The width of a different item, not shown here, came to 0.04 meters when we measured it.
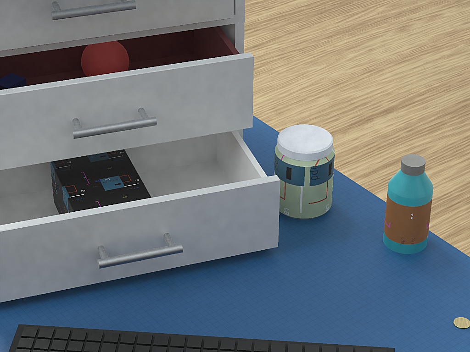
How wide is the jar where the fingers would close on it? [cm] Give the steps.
Distance from the camera: about 155.4 cm
Edge pixels: (274, 171), (333, 172)
Apparent span = sqrt((333 - 274)^2 + (172 - 171)^2) = 59 px
Focal length: about 1180 px
Real span = distance from the camera * apparent span / focal length = 155.4 * 59 / 1180 = 7.8 cm
